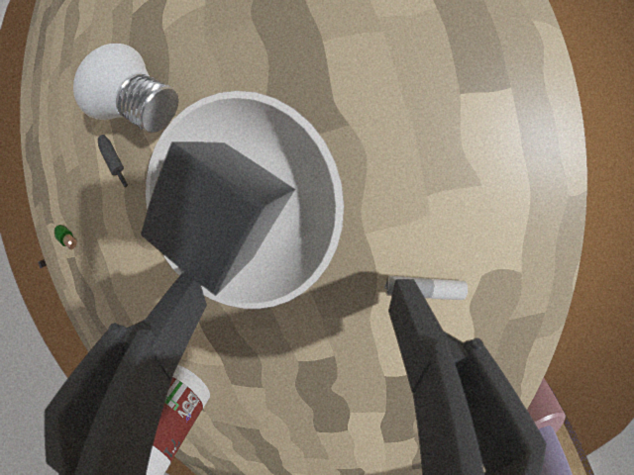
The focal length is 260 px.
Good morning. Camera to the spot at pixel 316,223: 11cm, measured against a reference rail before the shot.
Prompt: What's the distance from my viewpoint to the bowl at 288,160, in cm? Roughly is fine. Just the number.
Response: 11

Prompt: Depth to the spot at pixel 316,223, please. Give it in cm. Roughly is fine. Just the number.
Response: 11

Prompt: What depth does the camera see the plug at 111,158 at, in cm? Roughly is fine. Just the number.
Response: 12

